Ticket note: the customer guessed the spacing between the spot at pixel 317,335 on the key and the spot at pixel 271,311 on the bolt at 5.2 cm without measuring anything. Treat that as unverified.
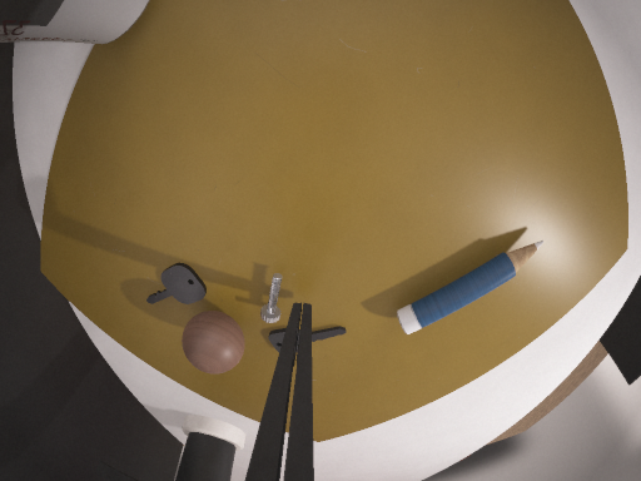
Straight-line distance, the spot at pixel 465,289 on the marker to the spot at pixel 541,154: 8.9 cm.
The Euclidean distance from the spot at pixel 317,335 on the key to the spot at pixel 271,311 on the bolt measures 3.7 cm.
